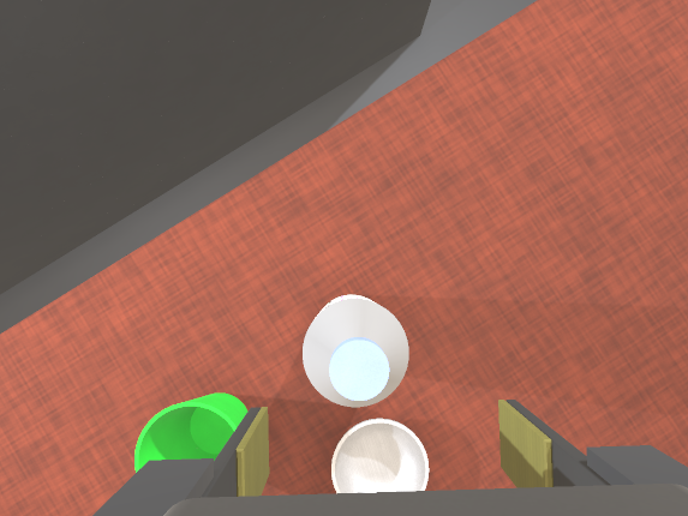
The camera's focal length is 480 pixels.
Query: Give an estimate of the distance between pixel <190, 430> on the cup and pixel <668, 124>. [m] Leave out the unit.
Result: 0.526
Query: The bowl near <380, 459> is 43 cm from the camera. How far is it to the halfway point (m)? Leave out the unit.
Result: 0.215
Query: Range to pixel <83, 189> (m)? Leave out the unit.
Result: 1.021
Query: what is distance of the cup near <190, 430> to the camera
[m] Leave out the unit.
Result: 0.431
